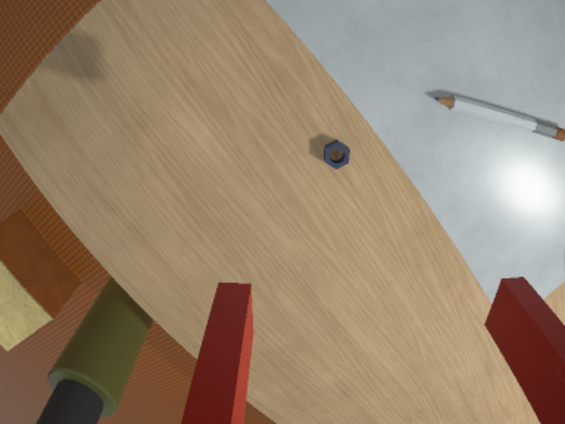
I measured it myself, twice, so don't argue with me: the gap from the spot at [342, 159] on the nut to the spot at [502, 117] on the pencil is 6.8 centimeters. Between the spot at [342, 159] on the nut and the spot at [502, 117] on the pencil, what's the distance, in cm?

6.8 centimeters

